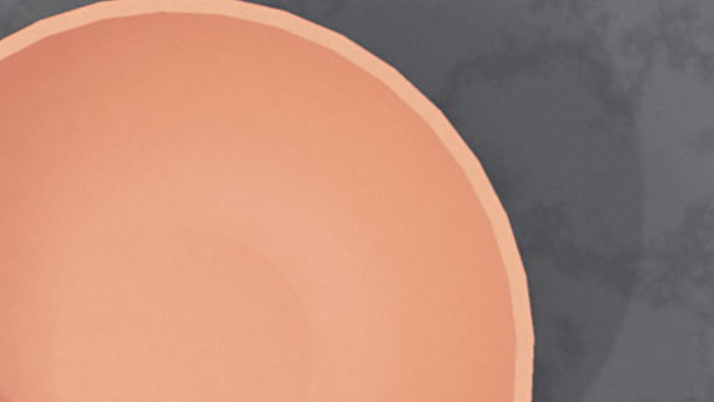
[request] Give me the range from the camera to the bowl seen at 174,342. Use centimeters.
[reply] 71.1 centimeters
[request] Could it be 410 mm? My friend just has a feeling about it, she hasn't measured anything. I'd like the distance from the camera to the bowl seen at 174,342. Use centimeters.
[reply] 71.1 centimeters
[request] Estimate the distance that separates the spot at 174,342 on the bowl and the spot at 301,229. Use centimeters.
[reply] 3.2 centimeters
